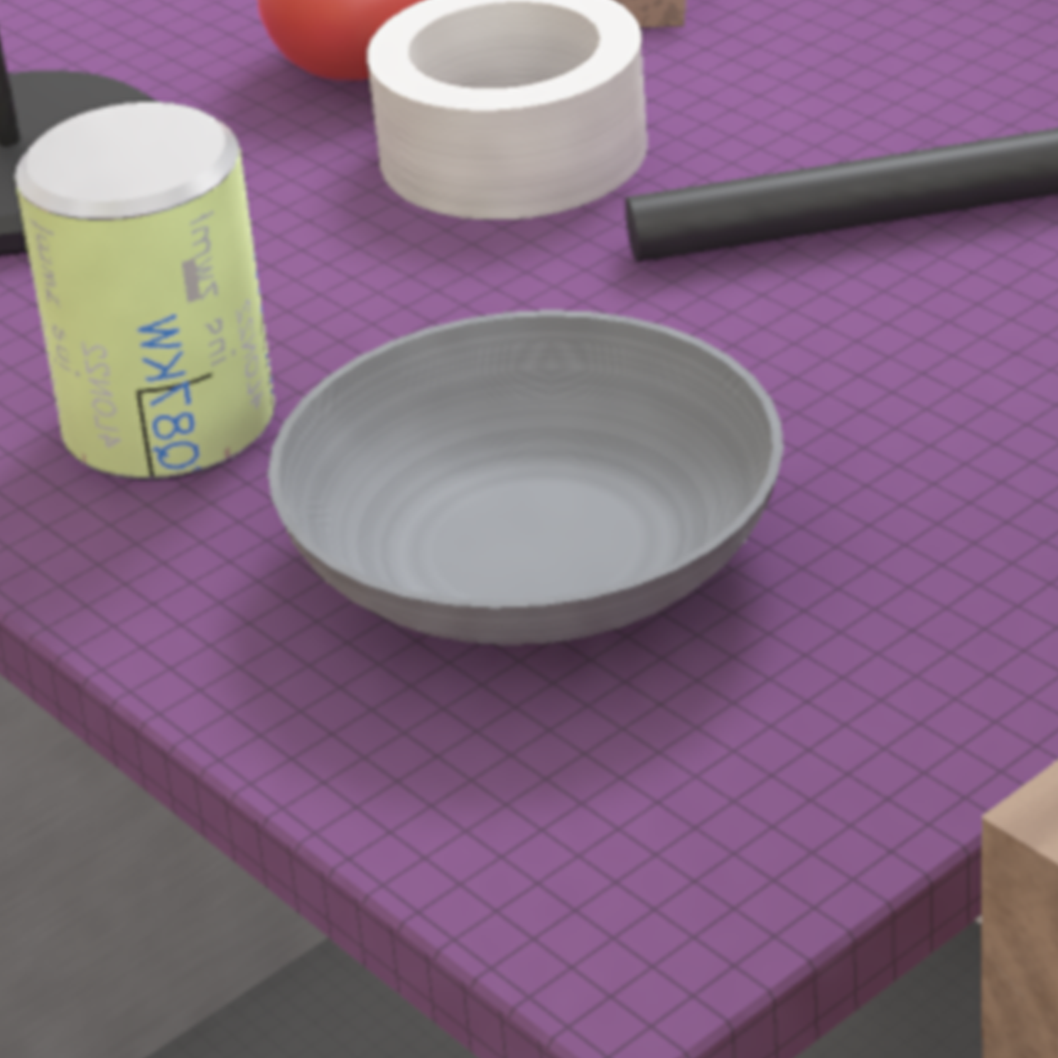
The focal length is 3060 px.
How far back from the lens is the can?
99.8 centimetres
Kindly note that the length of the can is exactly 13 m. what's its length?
13 m can't be right. It looks like about 12.6 centimetres.
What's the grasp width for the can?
7.2 centimetres
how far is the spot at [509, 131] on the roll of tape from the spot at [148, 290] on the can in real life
20.4 centimetres
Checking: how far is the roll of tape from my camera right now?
115.3 centimetres
